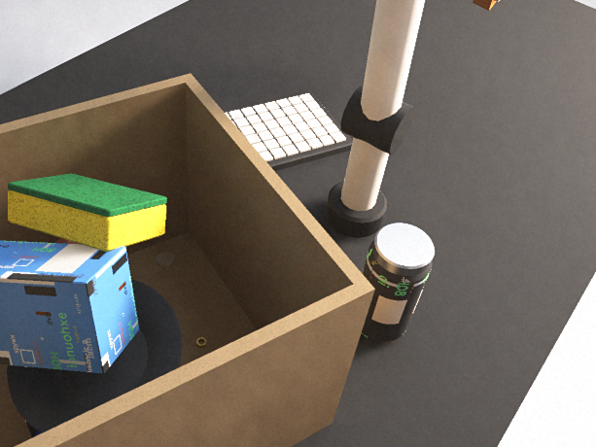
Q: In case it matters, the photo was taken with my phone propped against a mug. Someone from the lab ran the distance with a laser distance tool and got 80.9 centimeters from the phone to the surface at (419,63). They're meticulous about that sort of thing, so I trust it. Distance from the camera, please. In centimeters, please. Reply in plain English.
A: It's 80.9 centimetres, as stated.
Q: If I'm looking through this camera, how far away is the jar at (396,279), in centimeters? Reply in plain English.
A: The depth is 46.8 centimetres.
